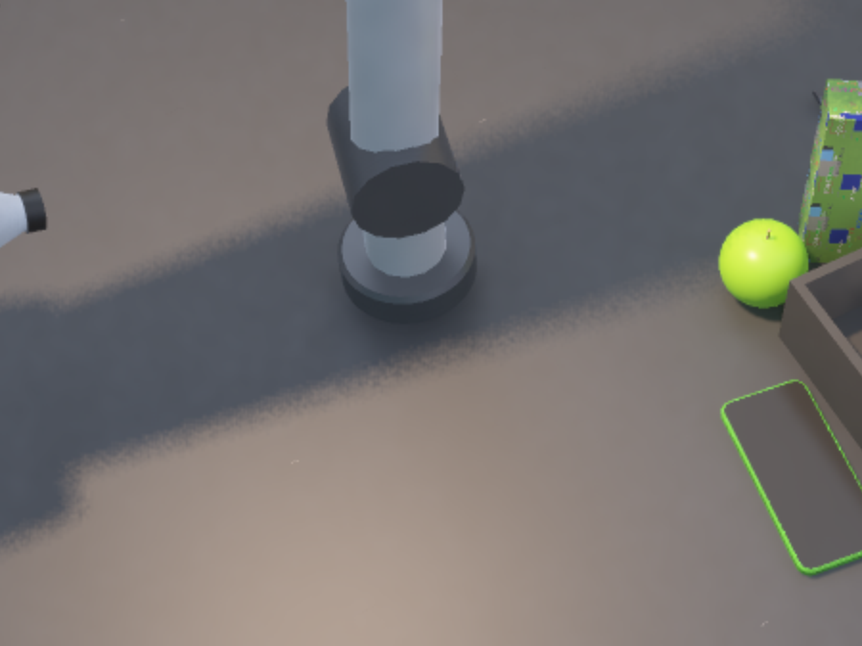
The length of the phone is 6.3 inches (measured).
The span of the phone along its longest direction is 6.3 inches.
